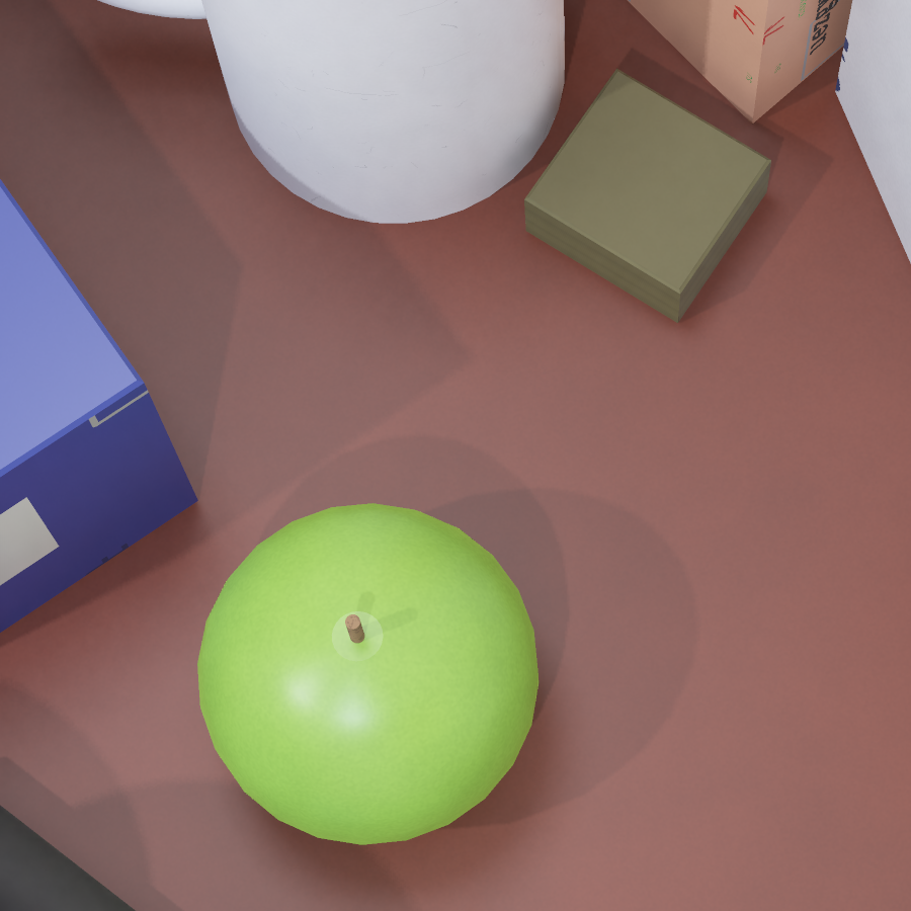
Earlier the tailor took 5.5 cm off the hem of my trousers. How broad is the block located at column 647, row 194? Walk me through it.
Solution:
Depth ≈ 55.9 cm
Edge pixels: (564, 144), (730, 245)
Apparent span = √((730 - 564)² + (245 - 144)²) = 194 px
Focal length ≈ 2930 px
Real span = depth · apparent span / focal length = 55.9 · 194 / 2930 = 3.7 cm
